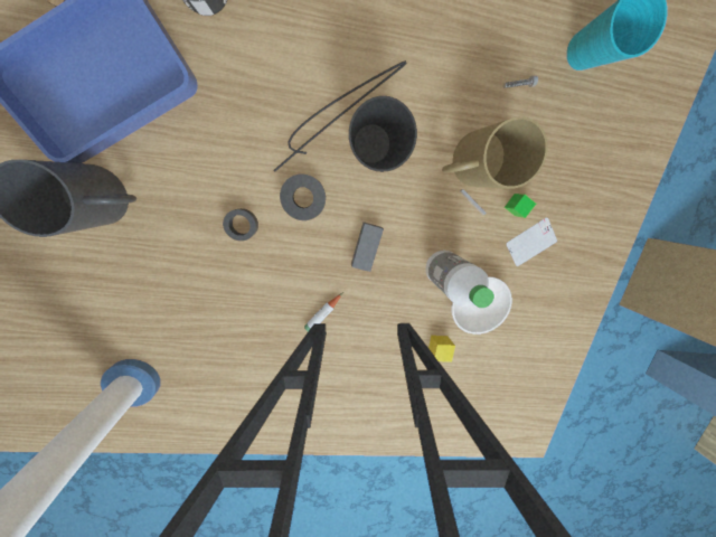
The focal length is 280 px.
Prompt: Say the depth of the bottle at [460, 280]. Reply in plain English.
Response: Maybe 41 cm.

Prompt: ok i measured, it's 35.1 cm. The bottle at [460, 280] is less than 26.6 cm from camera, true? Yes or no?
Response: no

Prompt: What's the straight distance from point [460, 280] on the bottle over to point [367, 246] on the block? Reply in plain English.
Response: 13.3 cm

